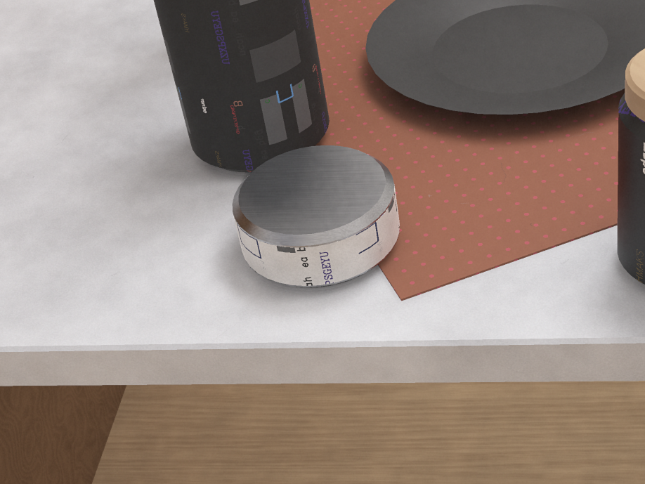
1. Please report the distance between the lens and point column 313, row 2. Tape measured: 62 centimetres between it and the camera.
You said it's 62 centimetres.
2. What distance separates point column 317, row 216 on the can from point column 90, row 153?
15.1 centimetres
